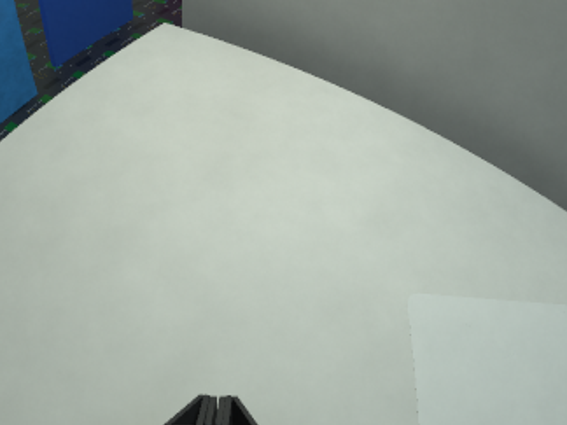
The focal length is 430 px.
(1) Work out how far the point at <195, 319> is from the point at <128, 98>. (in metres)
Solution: Around 0.341 m
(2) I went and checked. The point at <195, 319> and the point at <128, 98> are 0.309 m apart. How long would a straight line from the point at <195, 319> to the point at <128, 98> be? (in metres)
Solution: 0.309 m
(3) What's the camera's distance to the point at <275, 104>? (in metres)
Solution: Around 0.534 m
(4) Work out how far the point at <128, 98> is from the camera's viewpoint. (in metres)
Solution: Around 0.502 m
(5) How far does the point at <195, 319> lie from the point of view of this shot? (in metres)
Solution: Around 0.343 m
